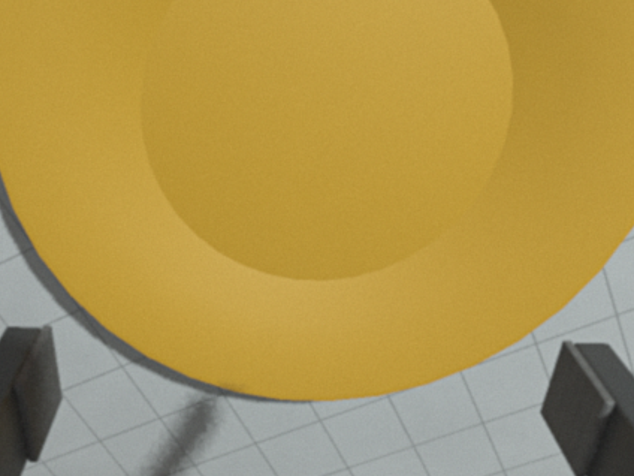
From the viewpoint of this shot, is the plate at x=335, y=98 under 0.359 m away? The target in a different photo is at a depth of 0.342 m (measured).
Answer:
Yep
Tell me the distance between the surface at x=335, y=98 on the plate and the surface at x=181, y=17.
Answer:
From the surface at x=335, y=98 on the plate to the surface at x=181, y=17 it is 0.059 m.
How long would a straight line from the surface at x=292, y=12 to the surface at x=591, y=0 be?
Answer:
Measured point to point, the surface at x=292, y=12 and the surface at x=591, y=0 are 0.092 m apart.
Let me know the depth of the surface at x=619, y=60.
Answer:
Relative to the camera, the surface at x=619, y=60 sits at a depth of 0.218 m.
